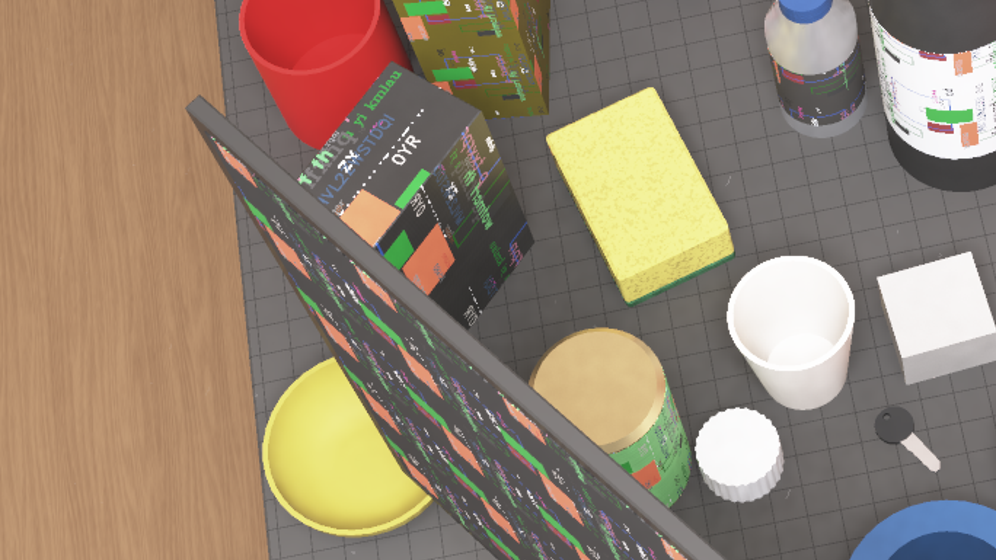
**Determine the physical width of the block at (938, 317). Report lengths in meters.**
Edge to edge, the block at (938, 317) spans 0.06 meters.

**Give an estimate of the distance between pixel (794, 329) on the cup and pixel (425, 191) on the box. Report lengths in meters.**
Taking depth into account, pixel (794, 329) on the cup and pixel (425, 191) on the box are 0.23 meters apart.

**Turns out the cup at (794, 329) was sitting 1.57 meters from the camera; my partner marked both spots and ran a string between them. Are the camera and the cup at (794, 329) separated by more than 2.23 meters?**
No

